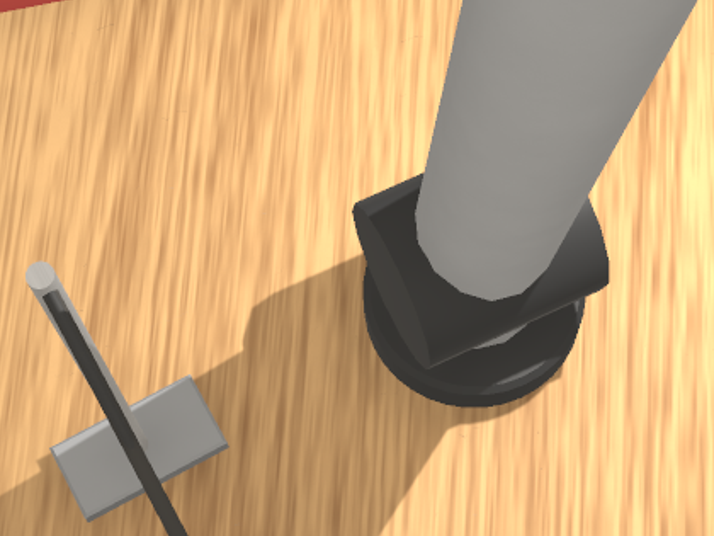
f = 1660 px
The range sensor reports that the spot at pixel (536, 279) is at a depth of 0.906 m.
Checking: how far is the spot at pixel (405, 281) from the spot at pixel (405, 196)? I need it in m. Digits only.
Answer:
0.053
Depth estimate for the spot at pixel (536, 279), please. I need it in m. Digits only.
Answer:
0.906
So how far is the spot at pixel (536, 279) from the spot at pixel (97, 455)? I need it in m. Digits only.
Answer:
0.289
